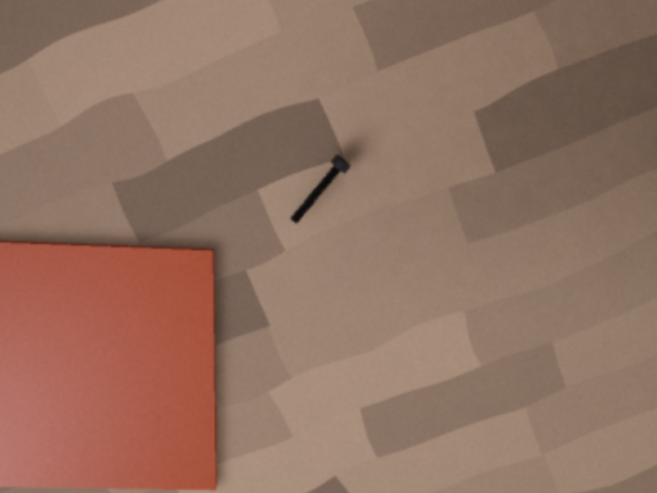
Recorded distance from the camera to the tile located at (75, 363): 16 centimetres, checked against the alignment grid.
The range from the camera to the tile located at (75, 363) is 16 centimetres.
